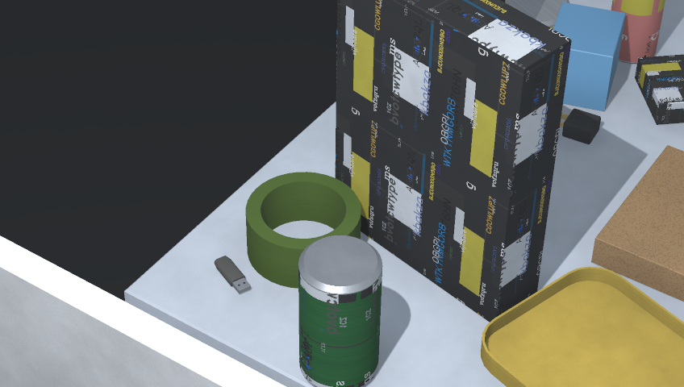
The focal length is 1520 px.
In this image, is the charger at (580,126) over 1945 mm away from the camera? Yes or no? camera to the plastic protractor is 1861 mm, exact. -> No.
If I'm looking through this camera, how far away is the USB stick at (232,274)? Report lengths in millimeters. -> 1342
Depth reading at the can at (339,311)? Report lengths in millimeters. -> 1184
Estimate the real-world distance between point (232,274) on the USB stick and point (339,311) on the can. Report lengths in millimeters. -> 186
